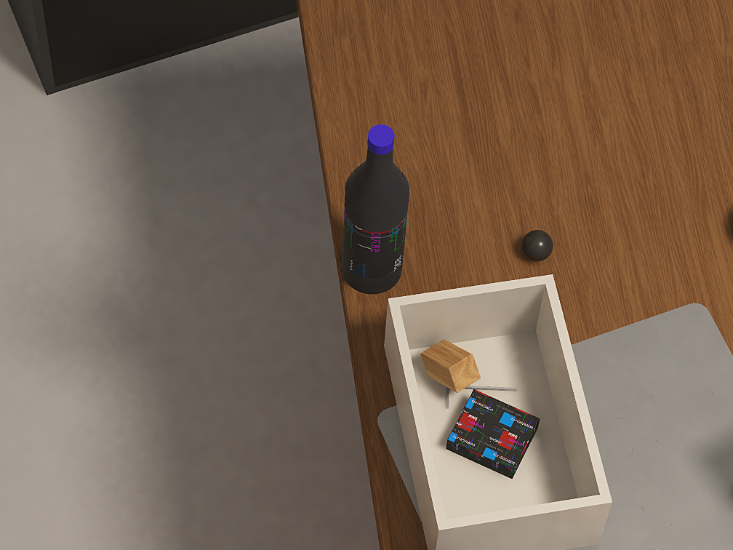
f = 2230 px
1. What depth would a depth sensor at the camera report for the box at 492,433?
265 centimetres
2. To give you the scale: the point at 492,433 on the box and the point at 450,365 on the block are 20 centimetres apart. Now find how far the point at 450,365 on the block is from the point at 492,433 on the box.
20 centimetres
